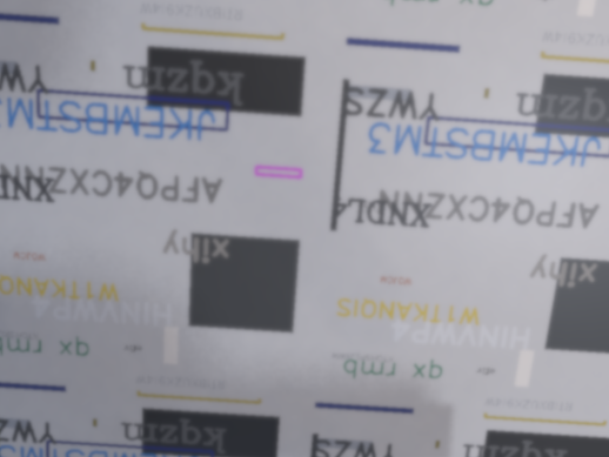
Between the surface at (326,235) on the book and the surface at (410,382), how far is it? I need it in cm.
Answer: Somewhere around 3.8 centimetres.
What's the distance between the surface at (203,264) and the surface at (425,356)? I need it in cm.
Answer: It comes to 5.2 centimetres.
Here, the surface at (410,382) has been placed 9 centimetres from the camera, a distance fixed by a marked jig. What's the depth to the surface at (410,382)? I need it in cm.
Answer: From what you told me, 9 centimetres.
